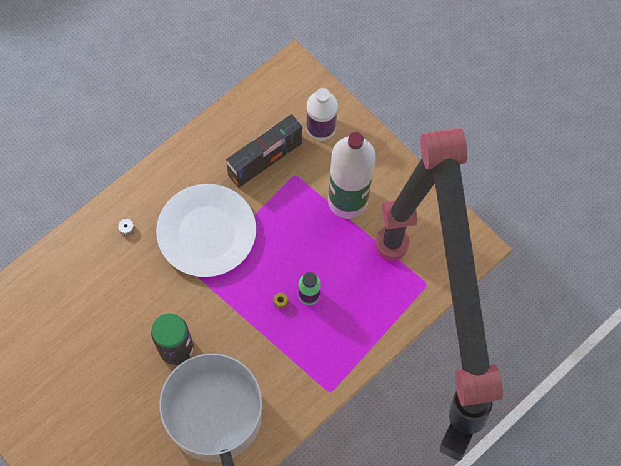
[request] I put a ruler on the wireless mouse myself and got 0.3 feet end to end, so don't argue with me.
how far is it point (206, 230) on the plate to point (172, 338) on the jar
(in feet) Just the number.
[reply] 1.1
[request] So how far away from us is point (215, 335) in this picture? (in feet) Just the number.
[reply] 7.4
